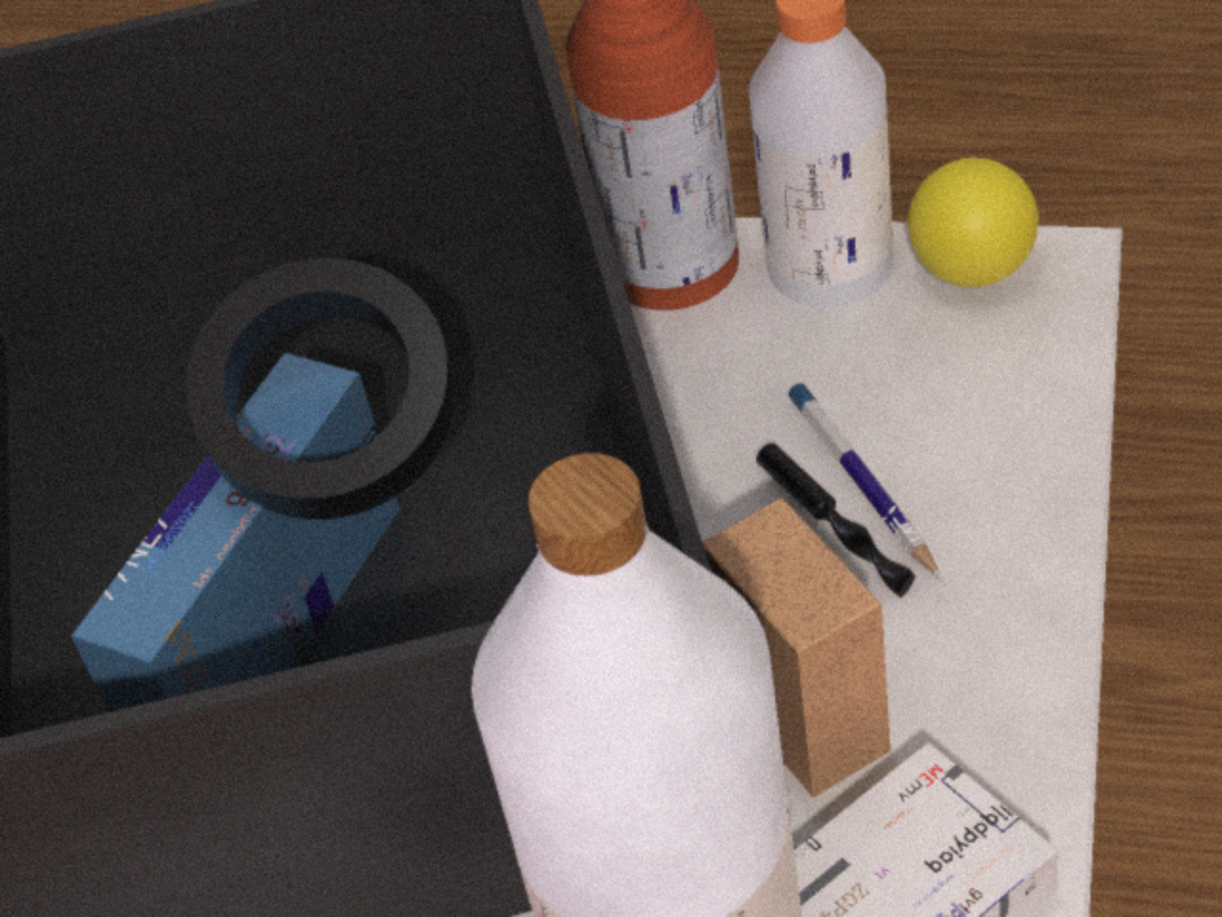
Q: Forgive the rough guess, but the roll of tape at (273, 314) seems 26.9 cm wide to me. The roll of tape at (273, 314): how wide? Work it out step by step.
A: Depth ~ 90.1 cm
Edge pixels: (195, 431), (445, 347)
Size in pixels = sqrt((445 - 195)**2 + (431 - 347)**2) = 264 px
Focal length ~ 2230 px
Actual size = depth * size in pixels / focal length = 90.1 * 264 / 2230 = 10.7 cm
